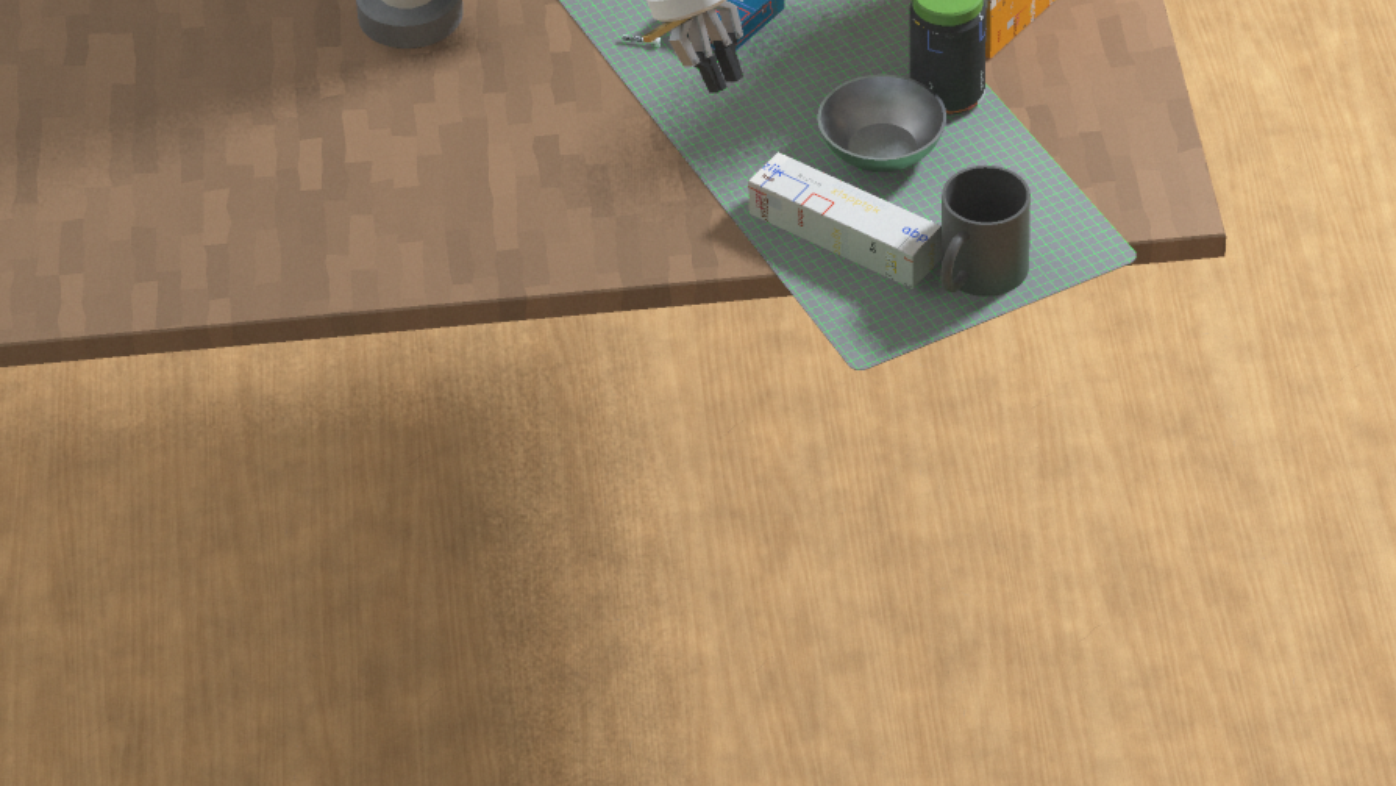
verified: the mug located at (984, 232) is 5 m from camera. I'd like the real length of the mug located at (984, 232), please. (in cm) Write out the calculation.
Depth = 500.0 cm (from the question)
Opposite edges: (986, 166), (986, 296)
Span in pixels = 296 − 166 = 130 px
Focal length ≈ 4470 px
Physical span = depth × span in pixels ÷ focal length = 500.0 × 130 ÷ 4470 = 14.5 cm
